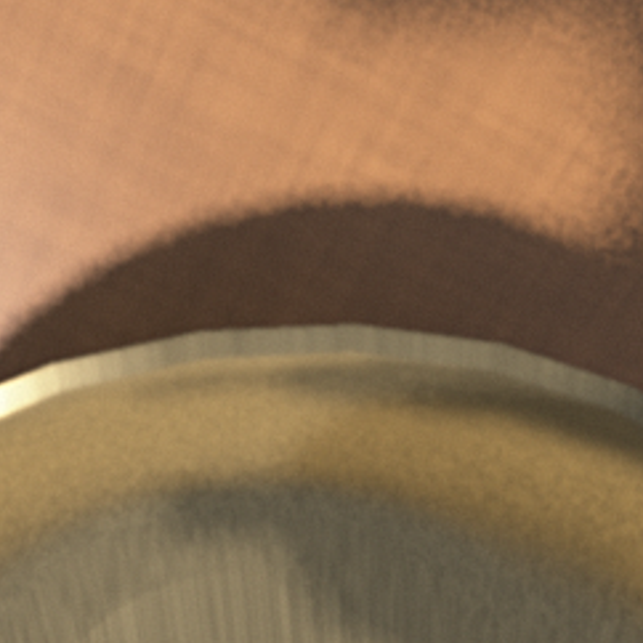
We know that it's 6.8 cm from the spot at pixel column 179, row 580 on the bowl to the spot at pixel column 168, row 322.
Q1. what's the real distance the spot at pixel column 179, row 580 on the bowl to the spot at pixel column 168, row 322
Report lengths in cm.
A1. 6.8

